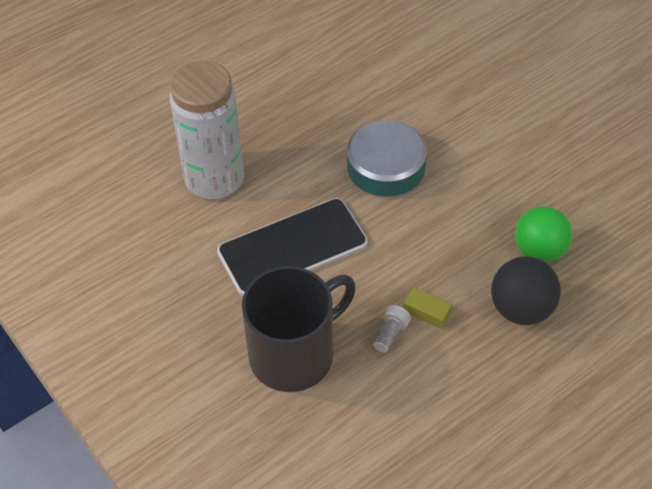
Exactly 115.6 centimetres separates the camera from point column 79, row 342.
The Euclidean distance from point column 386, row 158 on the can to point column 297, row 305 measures 20.2 centimetres.
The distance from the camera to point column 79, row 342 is 115.6 centimetres.
